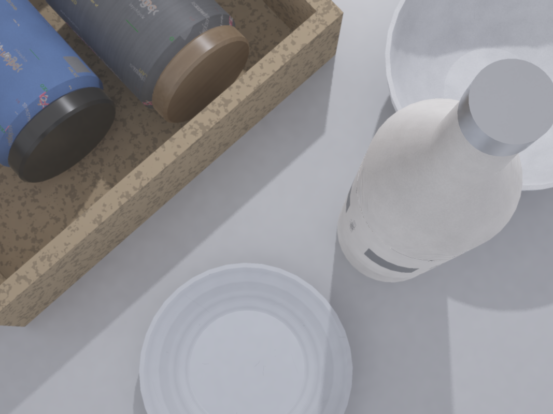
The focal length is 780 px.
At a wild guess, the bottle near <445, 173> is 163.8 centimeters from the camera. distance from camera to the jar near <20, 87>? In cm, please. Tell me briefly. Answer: The depth of the jar near <20, 87> is 48.3 centimeters.
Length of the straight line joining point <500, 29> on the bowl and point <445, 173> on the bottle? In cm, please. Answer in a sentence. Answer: The vector from point <500, 29> on the bowl to point <445, 173> on the bottle has a length of 29.7 centimeters.
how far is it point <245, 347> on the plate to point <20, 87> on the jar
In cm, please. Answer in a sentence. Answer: The direct distance between point <245, 347> on the plate and point <20, 87> on the jar works out to 22.8 centimeters.
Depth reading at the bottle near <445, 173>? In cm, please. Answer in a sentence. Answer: Seen from the camera, the bottle near <445, 173> lies at a depth of 31.8 centimeters.
